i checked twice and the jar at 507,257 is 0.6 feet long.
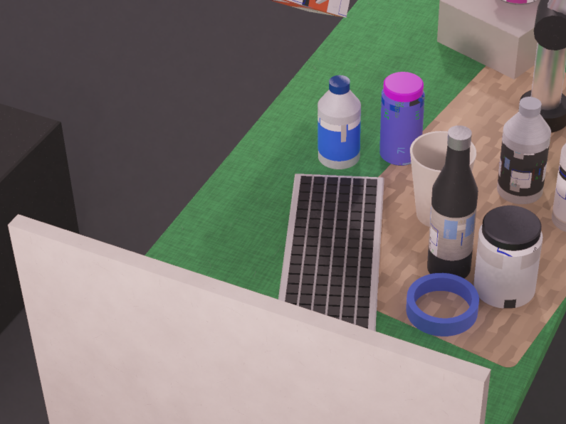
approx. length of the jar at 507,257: 0.6 feet
